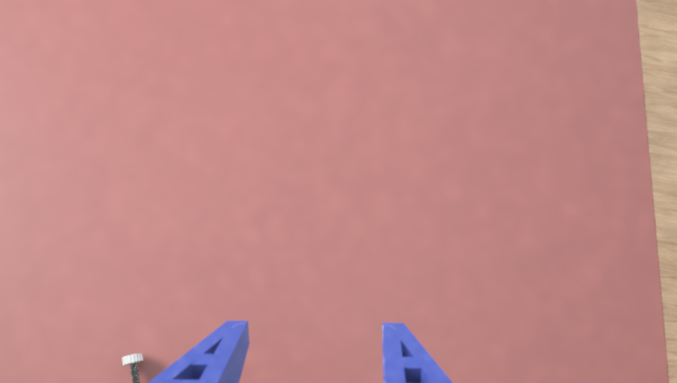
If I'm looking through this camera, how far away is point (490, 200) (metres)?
Roughly 0.265 metres from the viewpoint.
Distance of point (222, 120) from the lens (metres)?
Close to 0.259 metres.
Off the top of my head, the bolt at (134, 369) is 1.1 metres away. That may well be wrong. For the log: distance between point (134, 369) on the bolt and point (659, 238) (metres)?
Estimated: 1.185 metres.
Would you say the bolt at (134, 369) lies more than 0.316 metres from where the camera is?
Nope
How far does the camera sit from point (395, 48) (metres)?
Its depth is about 0.285 metres.
